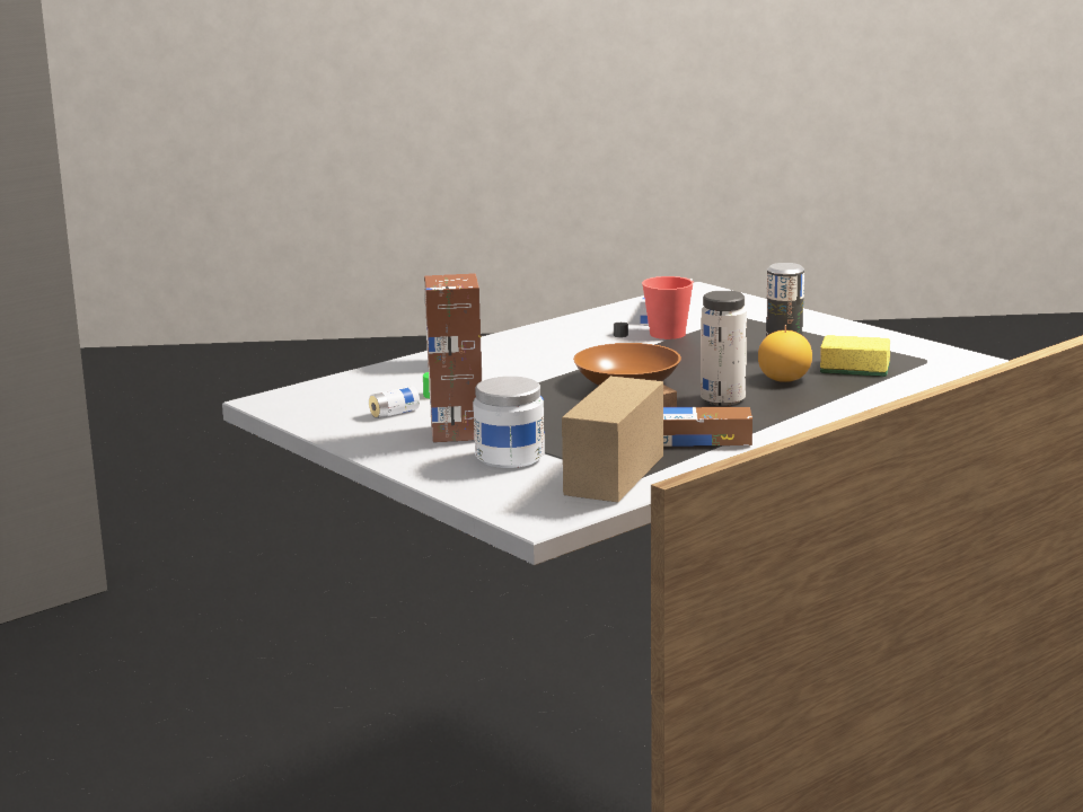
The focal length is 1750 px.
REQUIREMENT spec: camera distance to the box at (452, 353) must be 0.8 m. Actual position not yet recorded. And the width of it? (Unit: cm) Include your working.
Depth ≈ 220.2 cm
Endpoints: (428, 359), (480, 356)
Span in pixels = √((480 − 428)² + (359 − 356)²) = 52 px
Actual span = depth × span in pixels ÷ focal length = 220.2 × 52 ÷ 1750 = 6.5 cm
